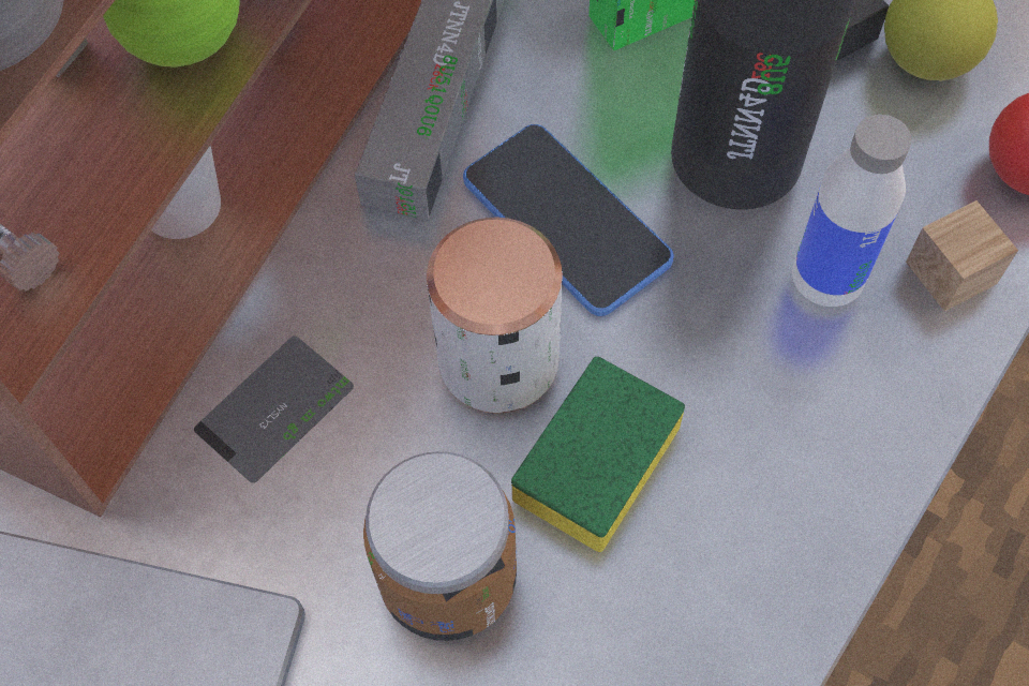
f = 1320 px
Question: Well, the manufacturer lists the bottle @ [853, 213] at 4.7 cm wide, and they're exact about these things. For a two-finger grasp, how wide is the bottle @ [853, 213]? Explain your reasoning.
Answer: Actual span ≈ 4.7 cm (as stated)
So the width is 4.7 cm.
